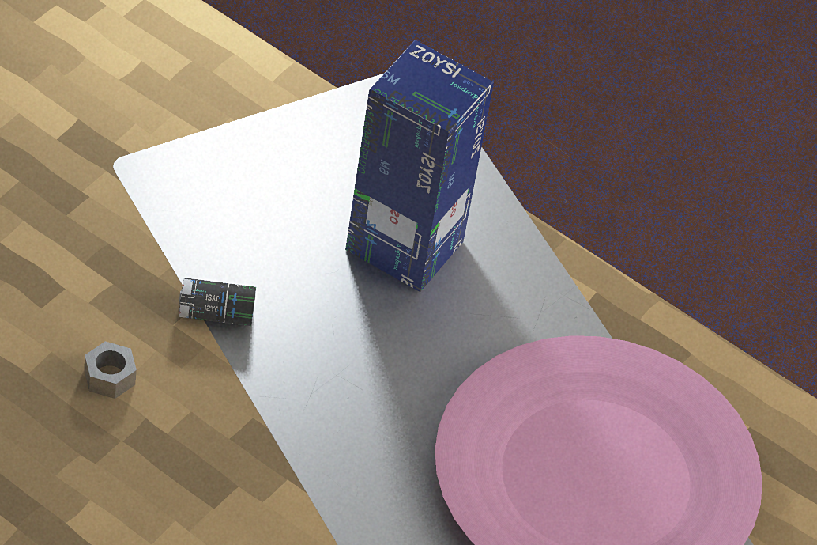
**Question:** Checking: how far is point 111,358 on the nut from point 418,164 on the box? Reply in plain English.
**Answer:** Straight-line distance, point 111,358 on the nut to point 418,164 on the box: 0.3 m.

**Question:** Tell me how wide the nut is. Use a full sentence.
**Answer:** The width across the nut works out to 0.04 m.

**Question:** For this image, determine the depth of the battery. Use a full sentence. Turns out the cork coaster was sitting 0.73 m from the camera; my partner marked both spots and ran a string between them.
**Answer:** The camera is separated from the battery by 2.76 m.

